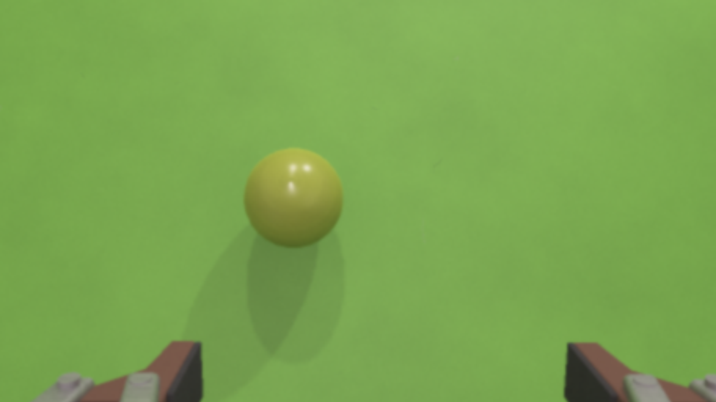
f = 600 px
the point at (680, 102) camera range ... 282 mm
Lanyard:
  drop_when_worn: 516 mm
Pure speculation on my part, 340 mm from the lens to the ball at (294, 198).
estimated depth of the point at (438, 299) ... 248 mm
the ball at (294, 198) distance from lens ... 219 mm
